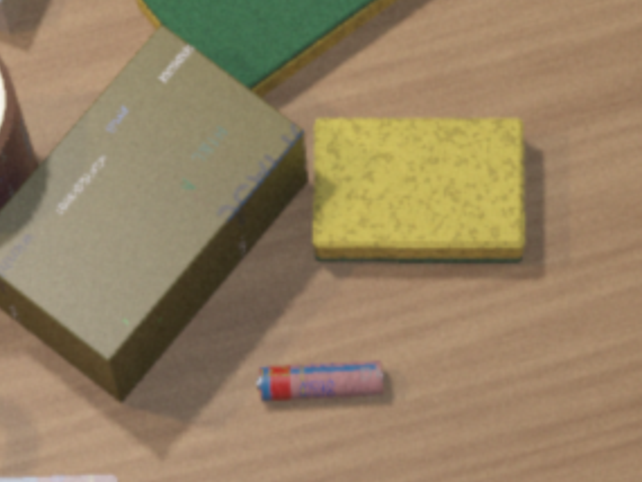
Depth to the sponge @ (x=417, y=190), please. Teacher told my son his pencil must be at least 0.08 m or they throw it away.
1.4 m
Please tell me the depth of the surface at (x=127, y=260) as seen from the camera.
1.35 m
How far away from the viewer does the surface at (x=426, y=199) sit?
1.4 m
